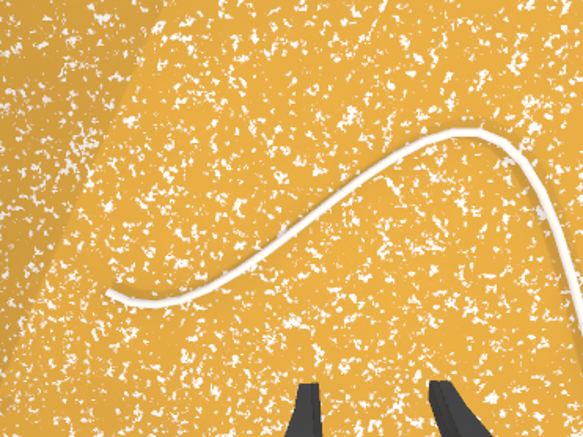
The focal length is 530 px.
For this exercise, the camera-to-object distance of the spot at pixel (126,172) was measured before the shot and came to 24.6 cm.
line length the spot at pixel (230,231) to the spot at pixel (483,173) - 11.4 cm
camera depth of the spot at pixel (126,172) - 24.6 cm
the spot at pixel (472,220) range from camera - 23 cm
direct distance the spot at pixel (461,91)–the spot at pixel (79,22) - 17 cm
